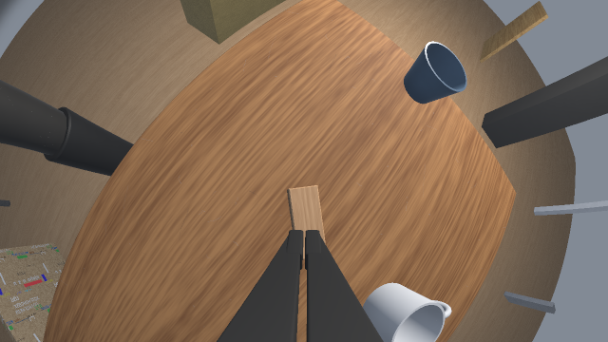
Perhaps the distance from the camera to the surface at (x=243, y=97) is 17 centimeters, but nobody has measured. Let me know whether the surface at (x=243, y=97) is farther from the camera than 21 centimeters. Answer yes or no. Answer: Yes
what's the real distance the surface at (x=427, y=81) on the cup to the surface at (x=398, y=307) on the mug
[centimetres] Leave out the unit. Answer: 29
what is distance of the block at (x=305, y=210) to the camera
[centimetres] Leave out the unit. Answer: 24
